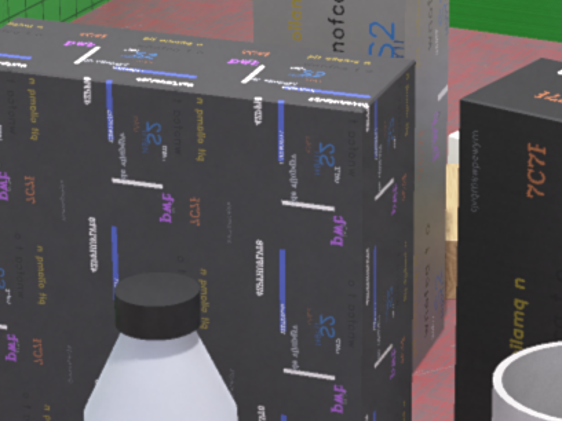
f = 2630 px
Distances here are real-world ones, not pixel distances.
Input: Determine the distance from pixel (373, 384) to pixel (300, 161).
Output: 9.6 cm
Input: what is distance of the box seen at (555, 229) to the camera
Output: 103.7 cm
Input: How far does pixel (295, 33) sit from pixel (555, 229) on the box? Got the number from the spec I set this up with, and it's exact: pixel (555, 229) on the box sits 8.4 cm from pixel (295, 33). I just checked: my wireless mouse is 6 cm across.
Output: 8.4 cm
